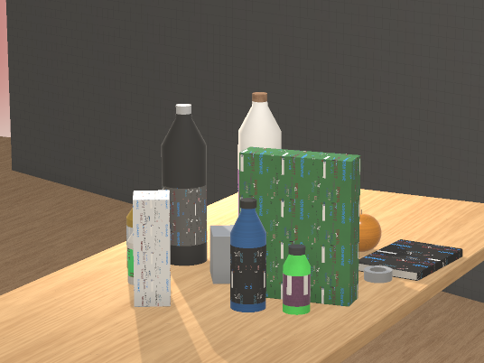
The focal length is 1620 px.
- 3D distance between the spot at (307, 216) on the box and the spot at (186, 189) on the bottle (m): 0.3
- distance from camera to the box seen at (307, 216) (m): 2.9
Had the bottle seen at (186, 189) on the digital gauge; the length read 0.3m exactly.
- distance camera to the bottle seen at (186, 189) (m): 3
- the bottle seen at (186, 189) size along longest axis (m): 0.3
